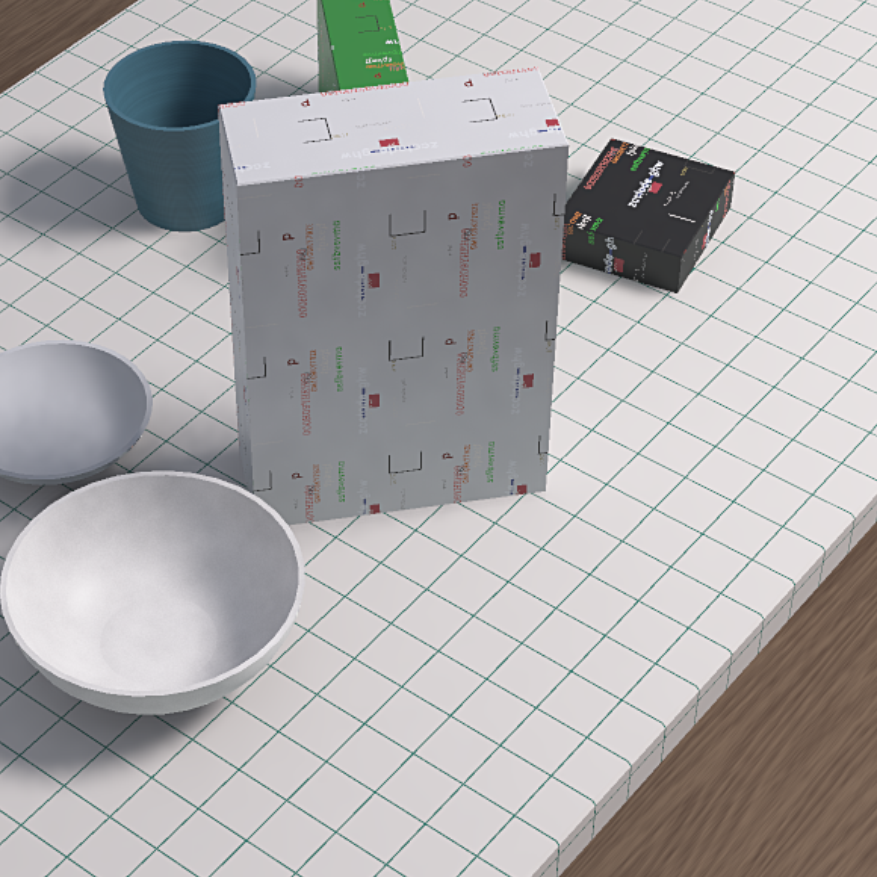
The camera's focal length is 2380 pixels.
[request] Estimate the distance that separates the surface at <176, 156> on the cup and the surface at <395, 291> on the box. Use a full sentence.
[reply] The 3D distance between the surface at <176, 156> on the cup and the surface at <395, 291> on the box comes to 26.6cm.
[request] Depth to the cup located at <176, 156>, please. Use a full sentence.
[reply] Seen from the camera, the cup located at <176, 156> lies at a depth of 134.3cm.
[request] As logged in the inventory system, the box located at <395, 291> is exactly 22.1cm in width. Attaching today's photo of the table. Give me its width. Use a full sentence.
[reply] The width of the box located at <395, 291> is 22.1cm.
